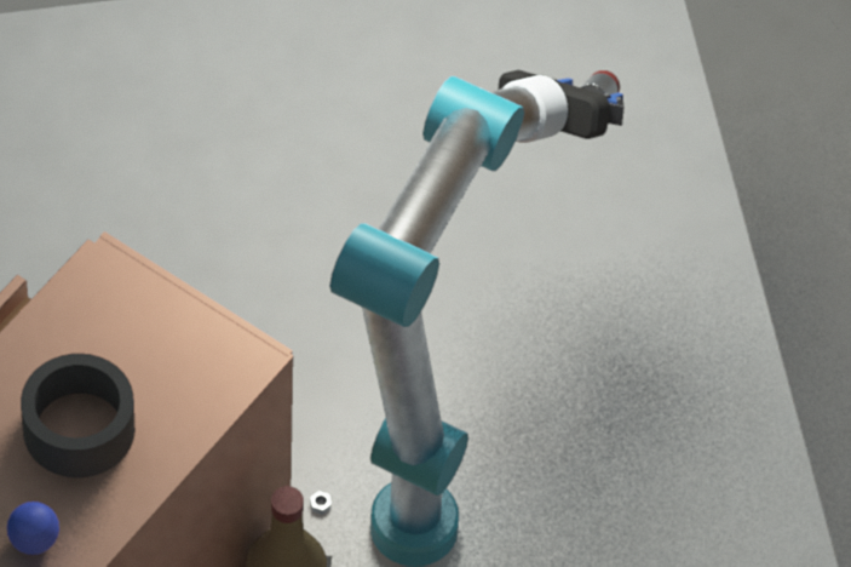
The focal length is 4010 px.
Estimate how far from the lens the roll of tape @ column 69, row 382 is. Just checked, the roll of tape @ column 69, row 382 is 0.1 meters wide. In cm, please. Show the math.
Real size ≈ 10.0 cm, as given
Opposite edges: (22, 418), (133, 412)
Size in the image = sqrt((133 - 22)^2 + (418 - 412)^2) = 111 px
Depth = focal length * real size / size in the image = 4010 * 10.0 / 111 = 361.3 cm
